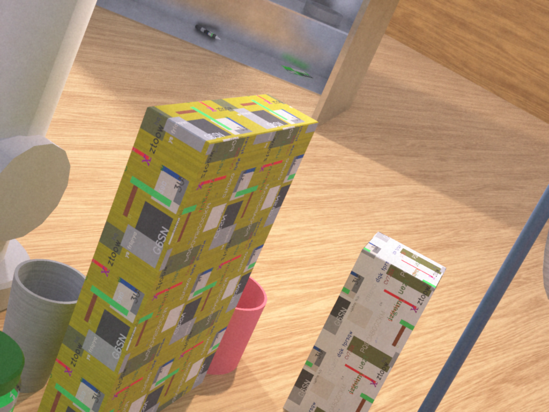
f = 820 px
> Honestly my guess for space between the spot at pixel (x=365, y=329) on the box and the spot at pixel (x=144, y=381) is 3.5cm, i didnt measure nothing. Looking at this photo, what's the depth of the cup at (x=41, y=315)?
Approximately 67.4cm.
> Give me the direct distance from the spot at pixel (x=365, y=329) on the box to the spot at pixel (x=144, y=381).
Approximately 22.6cm.
